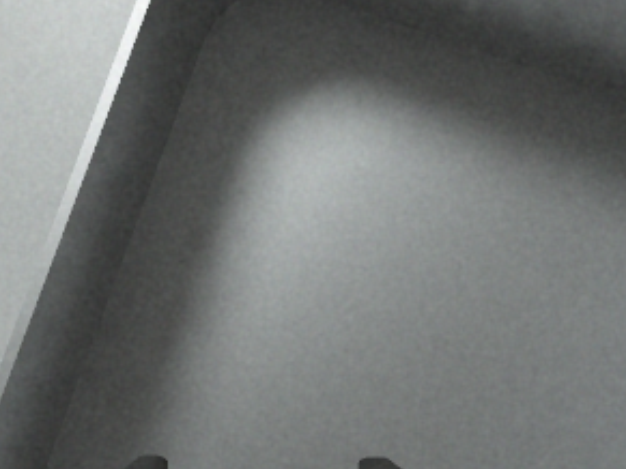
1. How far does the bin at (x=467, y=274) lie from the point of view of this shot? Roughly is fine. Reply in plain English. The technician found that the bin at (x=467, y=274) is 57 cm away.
According to the information above, 57 cm.
